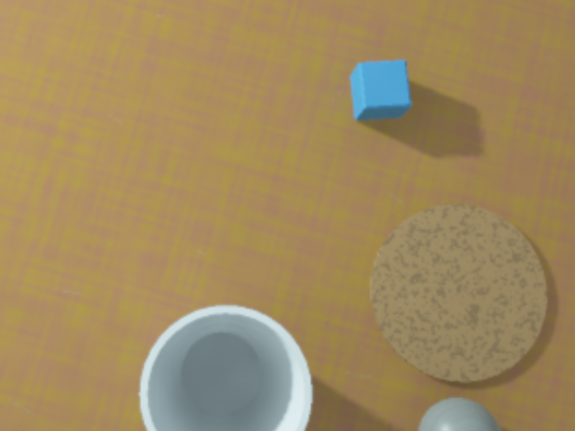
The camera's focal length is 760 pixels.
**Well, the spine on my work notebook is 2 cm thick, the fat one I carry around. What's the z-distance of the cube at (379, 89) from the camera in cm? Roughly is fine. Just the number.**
42

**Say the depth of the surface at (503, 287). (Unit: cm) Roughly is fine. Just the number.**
44

